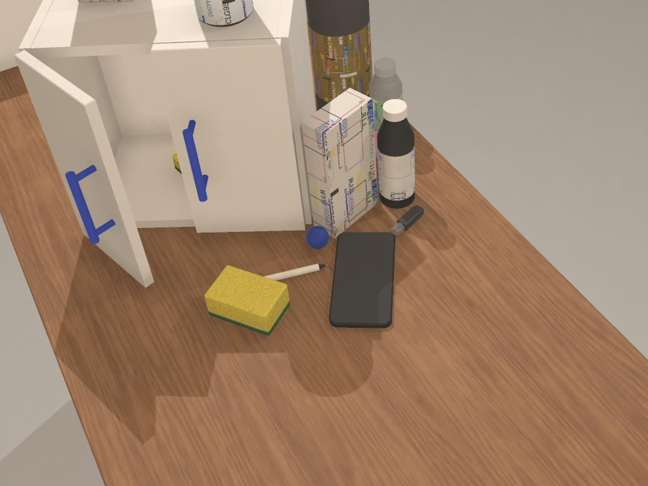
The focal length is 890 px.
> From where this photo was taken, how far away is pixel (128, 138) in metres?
1.334 m
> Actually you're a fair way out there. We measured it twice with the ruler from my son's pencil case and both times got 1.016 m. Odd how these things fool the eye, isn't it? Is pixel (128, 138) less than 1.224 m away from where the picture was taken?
Yes
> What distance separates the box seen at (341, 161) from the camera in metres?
0.835 m
